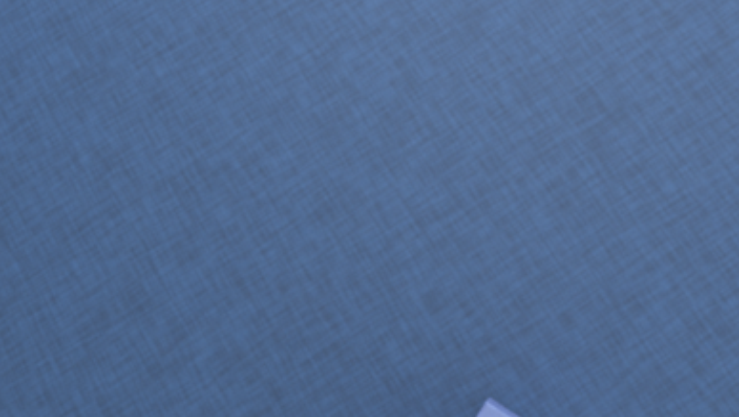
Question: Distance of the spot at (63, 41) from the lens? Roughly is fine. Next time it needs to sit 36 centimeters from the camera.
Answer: 35 centimeters from the camera.

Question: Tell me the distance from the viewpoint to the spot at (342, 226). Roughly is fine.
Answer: Looks like 32 centimeters.

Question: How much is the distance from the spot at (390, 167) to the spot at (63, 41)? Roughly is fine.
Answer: About 15 centimeters.

